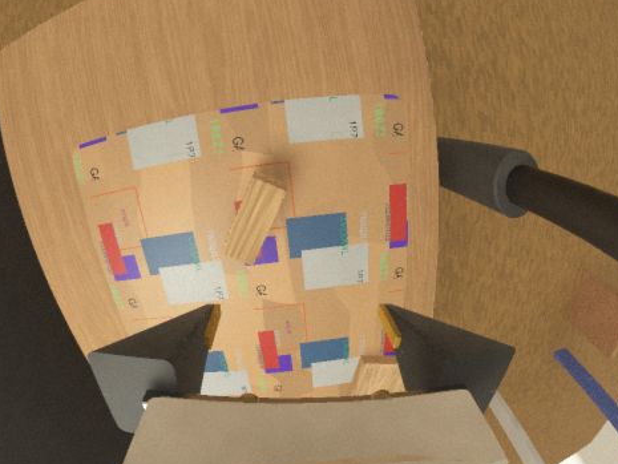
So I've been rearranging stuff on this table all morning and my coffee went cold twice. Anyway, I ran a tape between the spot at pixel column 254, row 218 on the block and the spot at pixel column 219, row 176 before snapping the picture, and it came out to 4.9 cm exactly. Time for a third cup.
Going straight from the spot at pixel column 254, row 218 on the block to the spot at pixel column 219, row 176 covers 4.9 cm.
